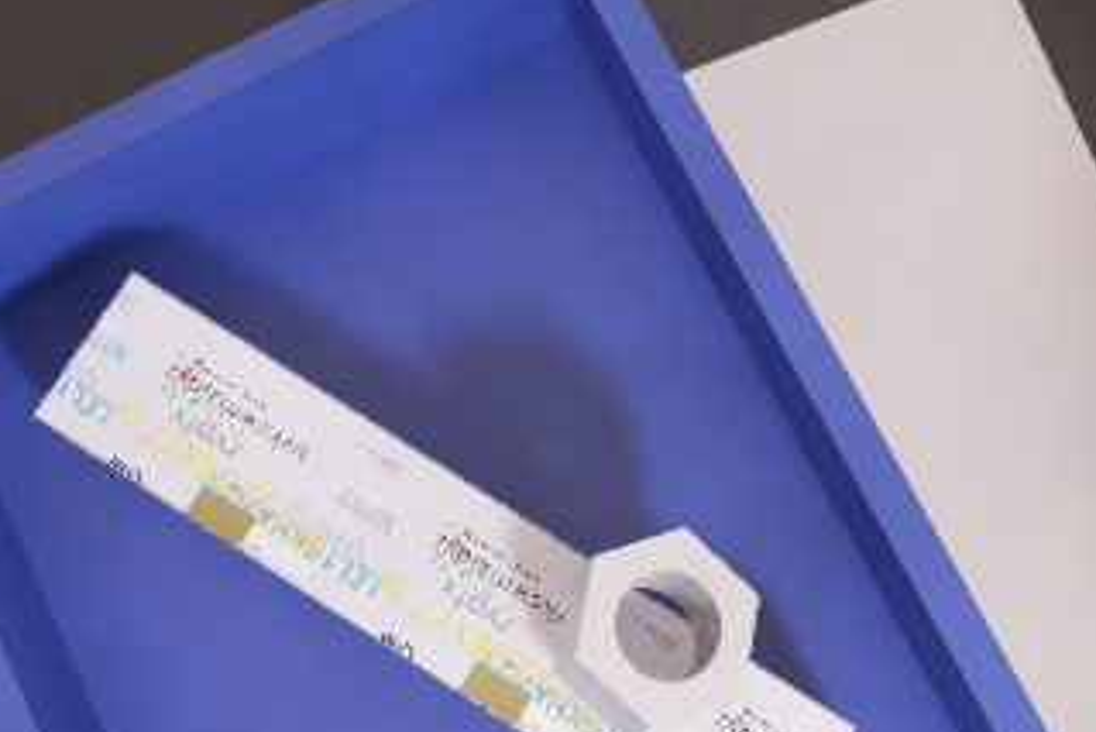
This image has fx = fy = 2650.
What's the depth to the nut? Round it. 57 cm
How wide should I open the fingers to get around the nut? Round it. 5 cm
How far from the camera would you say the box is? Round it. 61 cm
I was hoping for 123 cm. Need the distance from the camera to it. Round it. 61 cm
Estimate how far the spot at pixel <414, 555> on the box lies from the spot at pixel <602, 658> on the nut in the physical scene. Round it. 6 cm
